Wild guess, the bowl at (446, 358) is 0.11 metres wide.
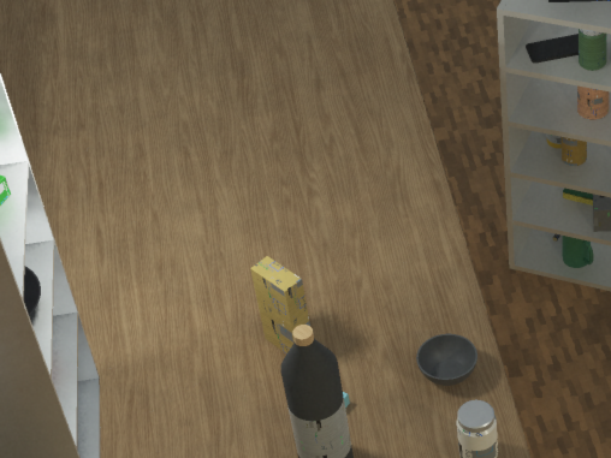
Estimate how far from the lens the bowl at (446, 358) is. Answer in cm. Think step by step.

Actual span ≈ 10.1 cm
Opposite edges: (416, 360), (476, 360)
Span in the image = 476 − 416 = 60 px
Focal length ≈ 1630 px
Distance from the camera = focal length × actual span / span in the image = 1630 × 10.1 / 60 = 274.4 cm
